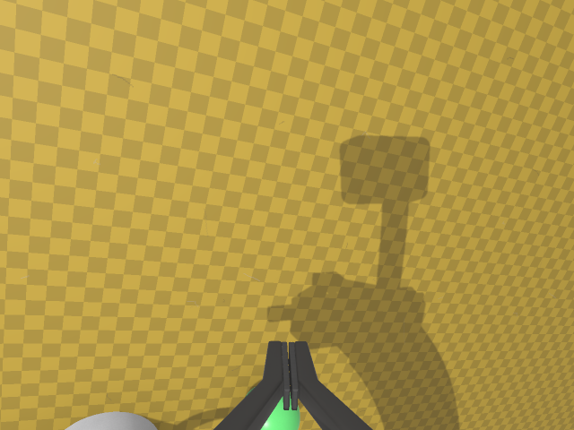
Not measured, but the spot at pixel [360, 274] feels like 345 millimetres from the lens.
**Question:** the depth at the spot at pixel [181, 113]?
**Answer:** 188 millimetres

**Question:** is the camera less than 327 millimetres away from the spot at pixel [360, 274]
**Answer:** yes

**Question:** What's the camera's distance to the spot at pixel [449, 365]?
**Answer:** 344 millimetres

